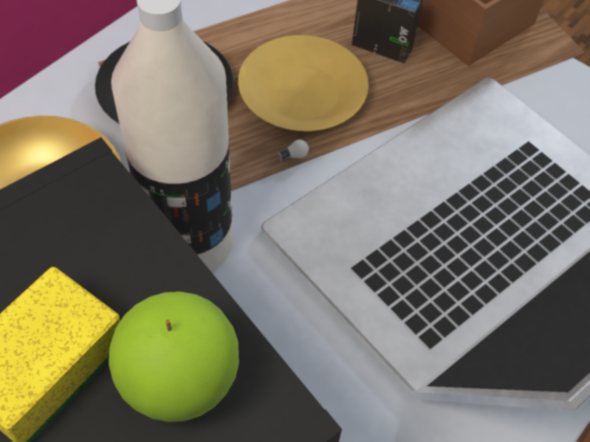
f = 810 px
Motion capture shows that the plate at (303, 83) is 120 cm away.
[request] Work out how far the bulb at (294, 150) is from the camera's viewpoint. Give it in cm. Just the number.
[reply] 110.9
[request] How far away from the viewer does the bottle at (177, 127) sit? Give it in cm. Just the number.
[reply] 77.9
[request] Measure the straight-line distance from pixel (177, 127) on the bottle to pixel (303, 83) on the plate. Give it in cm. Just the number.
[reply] 45.4
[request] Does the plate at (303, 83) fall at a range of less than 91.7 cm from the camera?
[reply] No.
